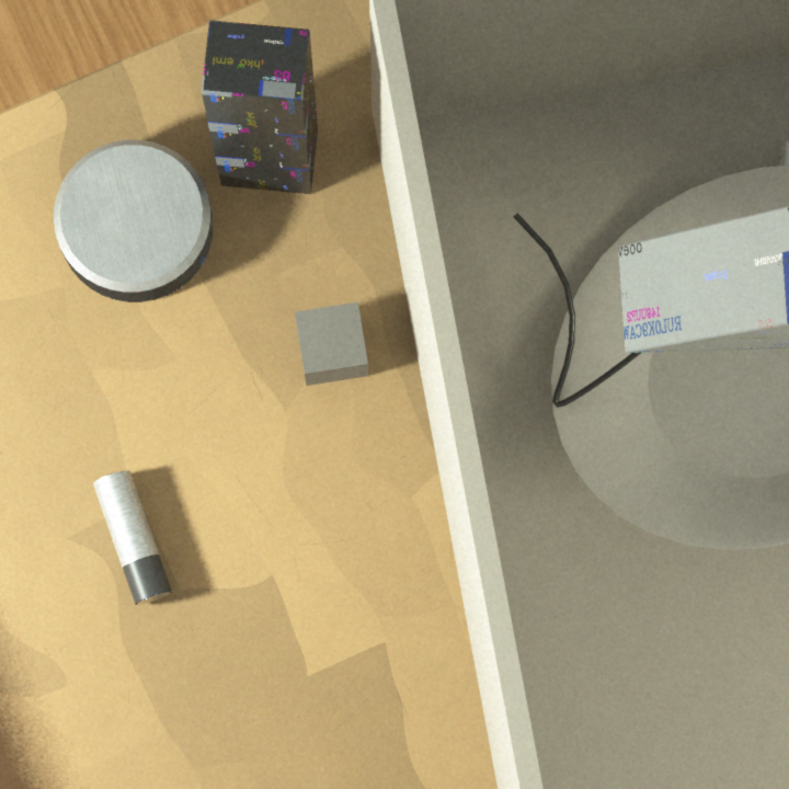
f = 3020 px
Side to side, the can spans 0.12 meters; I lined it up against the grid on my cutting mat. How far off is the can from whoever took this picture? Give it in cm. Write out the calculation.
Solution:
Physical size = 12.0 cm (as stated)
Endpoints: (60, 247), (207, 194)
Apparent size = √((207 − 60)² + (247 − 194)²) = 156 px
Depth = focal length × physical size / apparent size = 3020 × 12.0 / 156 = 232.3 cm
